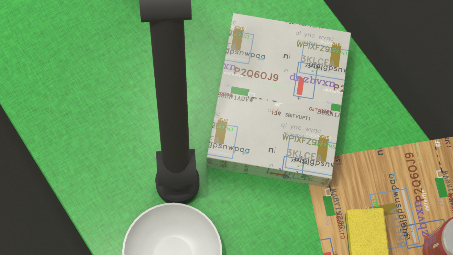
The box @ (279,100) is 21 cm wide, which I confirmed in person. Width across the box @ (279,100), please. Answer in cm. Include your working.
Actual span ≈ 21.0 cm, as given
So the width is 21.0 cm.
